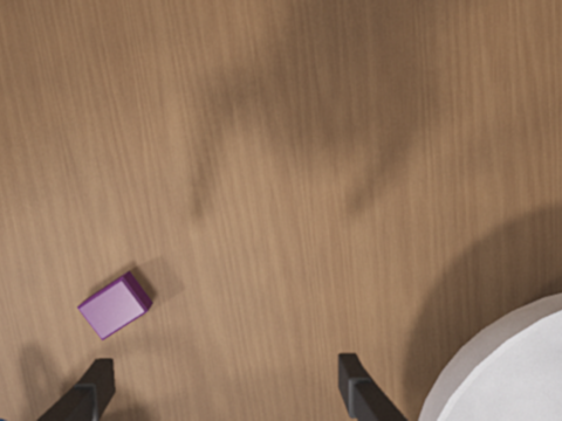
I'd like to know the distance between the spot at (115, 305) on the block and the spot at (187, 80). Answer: About 122 mm.
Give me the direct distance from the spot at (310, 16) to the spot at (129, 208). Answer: Roughly 135 mm in a straight line.
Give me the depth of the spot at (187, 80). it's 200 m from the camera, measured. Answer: 200 m can't be right. It looks like about 205 mm.
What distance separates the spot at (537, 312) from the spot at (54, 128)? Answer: Around 241 mm, point to point.
